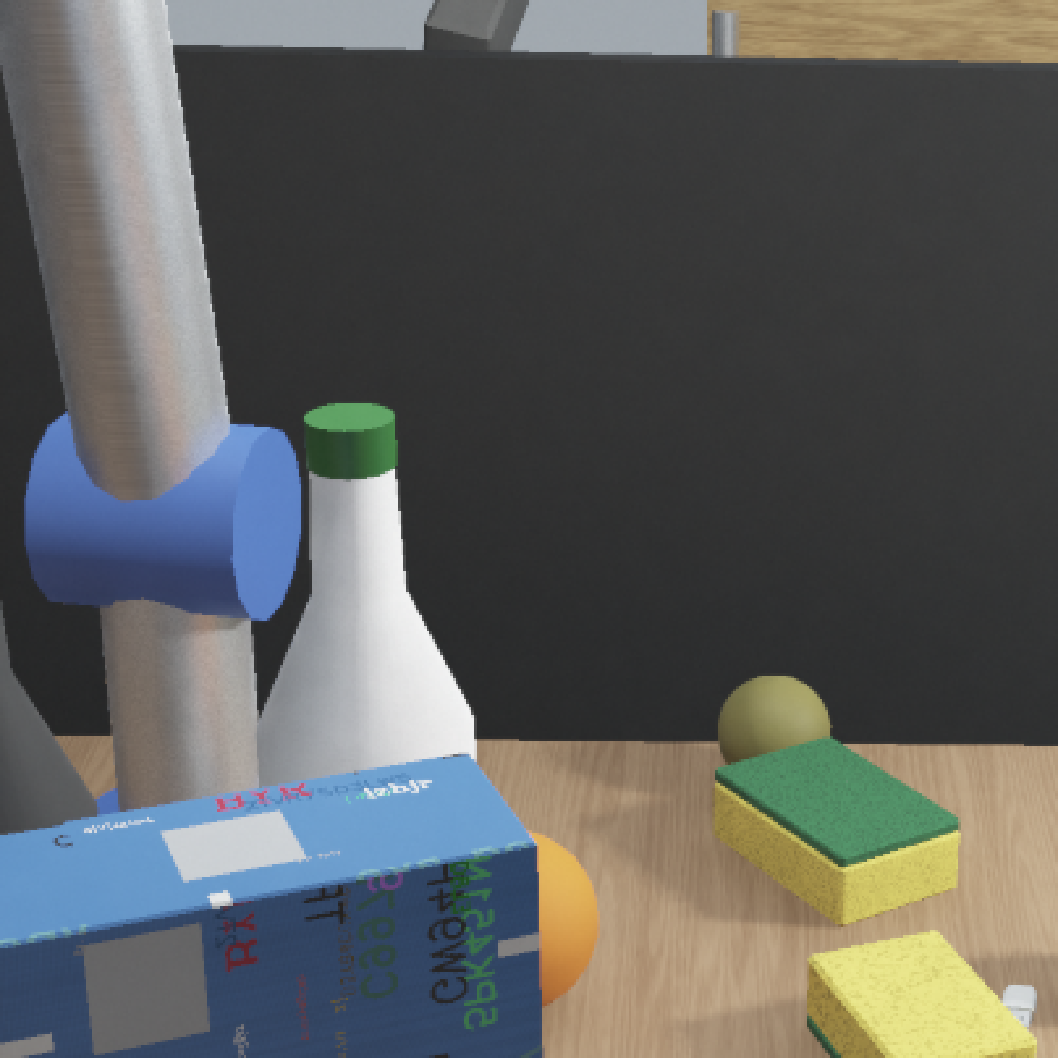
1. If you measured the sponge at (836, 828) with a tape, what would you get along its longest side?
12 cm
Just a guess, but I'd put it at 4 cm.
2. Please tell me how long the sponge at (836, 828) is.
12 cm
